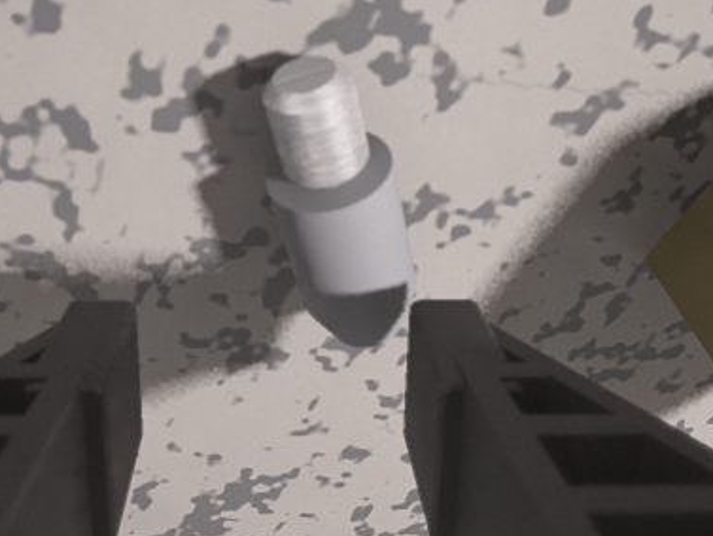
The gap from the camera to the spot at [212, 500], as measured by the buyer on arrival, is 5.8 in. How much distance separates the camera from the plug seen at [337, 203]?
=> 3.7 in
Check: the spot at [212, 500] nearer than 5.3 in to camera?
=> No
